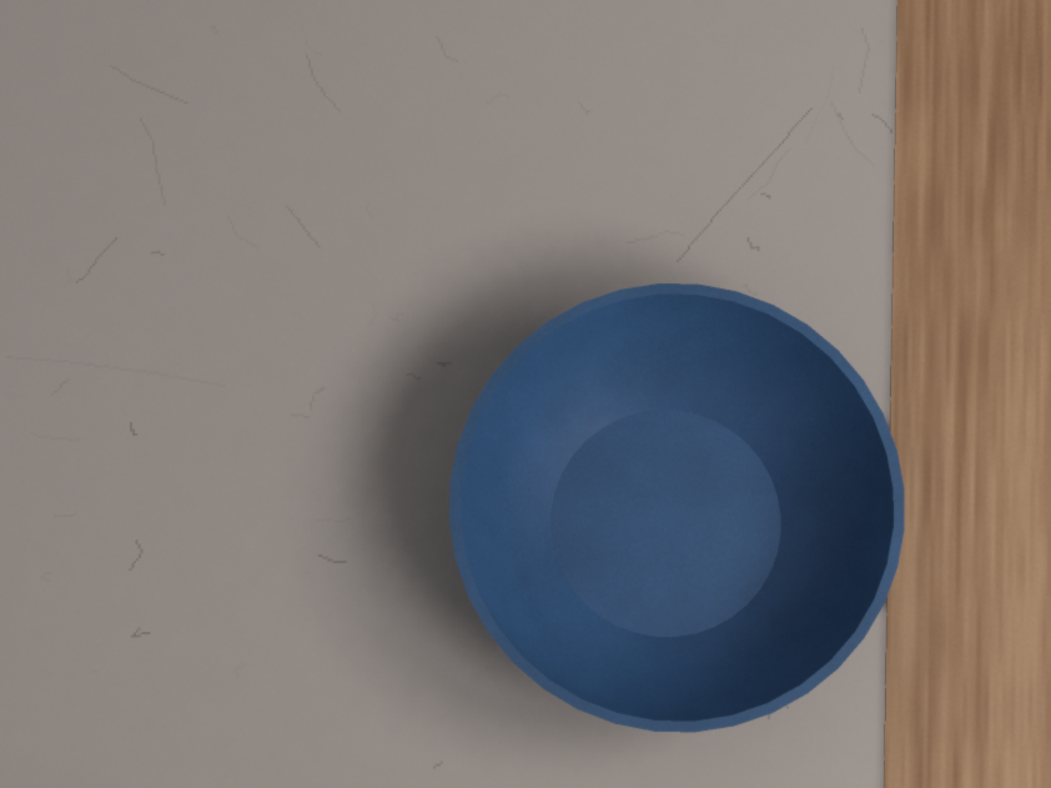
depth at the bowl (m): 0.569
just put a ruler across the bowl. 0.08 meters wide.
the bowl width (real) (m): 0.08
